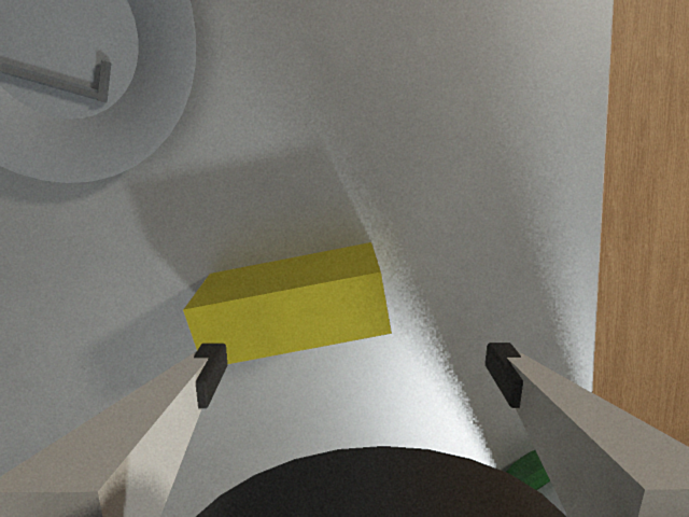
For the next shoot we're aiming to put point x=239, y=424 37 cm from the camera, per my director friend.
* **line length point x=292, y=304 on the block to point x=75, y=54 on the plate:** 17.3 cm.
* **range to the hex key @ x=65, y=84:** 22.8 cm.
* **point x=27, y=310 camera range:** 27.7 cm.
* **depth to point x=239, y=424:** 31 cm.
